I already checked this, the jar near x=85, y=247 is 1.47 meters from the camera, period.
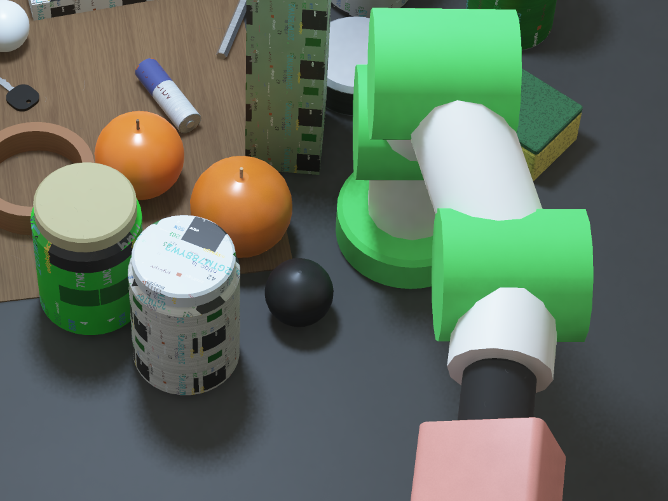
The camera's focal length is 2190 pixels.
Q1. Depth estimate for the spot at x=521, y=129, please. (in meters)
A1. Approx. 1.64 meters

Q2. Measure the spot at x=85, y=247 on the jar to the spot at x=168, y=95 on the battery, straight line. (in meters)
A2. Approx. 0.23 meters

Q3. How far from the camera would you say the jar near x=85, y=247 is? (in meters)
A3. 1.47 meters

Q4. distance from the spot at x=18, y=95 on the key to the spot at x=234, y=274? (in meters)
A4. Approx. 0.31 meters

